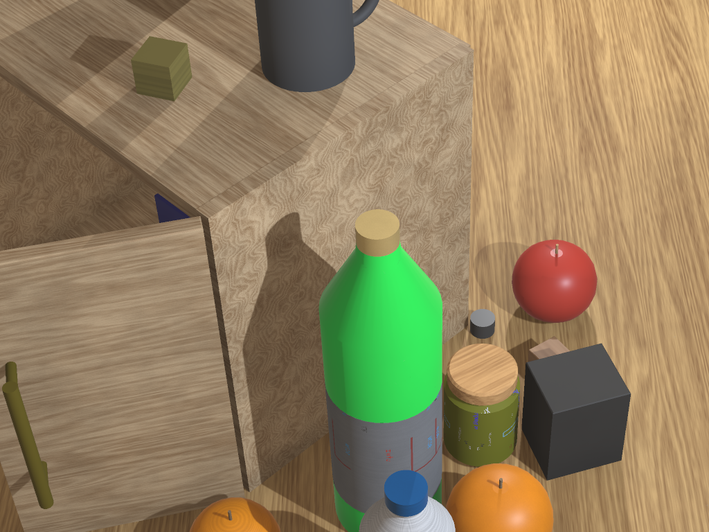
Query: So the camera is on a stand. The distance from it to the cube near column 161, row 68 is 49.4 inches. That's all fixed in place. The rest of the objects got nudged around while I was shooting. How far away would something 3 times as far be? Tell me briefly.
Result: It works out to 148.2 inches.
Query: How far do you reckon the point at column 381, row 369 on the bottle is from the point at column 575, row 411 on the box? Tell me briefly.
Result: 9.8 inches
